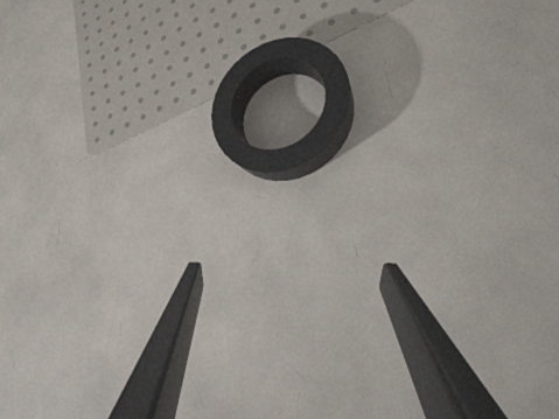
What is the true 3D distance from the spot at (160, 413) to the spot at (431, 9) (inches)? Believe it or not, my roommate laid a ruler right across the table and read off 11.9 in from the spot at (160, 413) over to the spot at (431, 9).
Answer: It comes to 11.9 in.
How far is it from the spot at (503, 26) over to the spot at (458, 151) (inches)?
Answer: I get 3.8 in.
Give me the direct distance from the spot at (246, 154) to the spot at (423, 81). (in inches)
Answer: Straight line: 5.5 in.
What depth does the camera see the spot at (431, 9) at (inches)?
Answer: The depth is 10.1 in.
